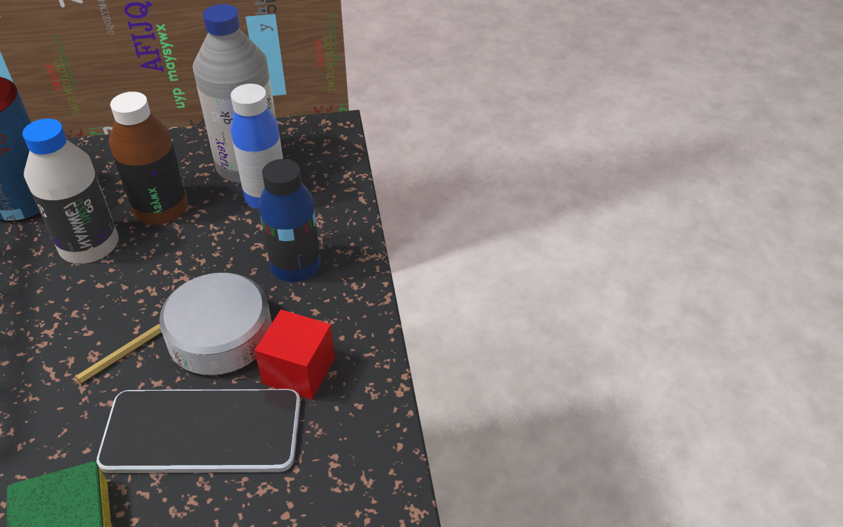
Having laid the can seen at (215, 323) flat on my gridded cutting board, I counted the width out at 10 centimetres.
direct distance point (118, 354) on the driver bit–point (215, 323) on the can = 10.4 centimetres
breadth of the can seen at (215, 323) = 10 centimetres
